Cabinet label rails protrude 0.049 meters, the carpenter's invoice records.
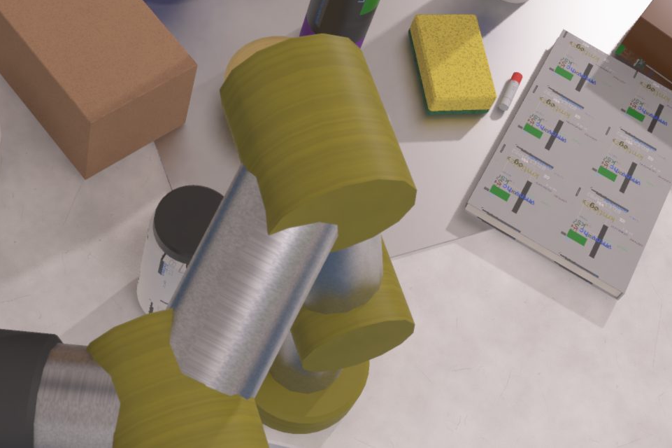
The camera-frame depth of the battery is 1.24 meters.
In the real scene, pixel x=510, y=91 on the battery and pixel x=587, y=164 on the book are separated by 0.1 meters, point to point.
